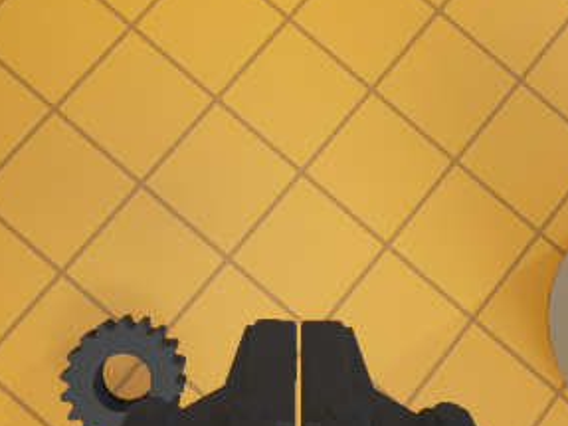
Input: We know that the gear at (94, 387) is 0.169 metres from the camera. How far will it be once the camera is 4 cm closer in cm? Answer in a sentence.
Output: It works out to 12.9 cm.
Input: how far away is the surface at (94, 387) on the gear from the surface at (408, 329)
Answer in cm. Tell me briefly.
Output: Straight line: 8.8 cm.
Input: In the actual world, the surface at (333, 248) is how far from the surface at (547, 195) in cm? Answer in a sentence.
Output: I get 6.7 cm.
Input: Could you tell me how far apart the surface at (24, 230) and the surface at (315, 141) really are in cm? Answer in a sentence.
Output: I get 8.7 cm.
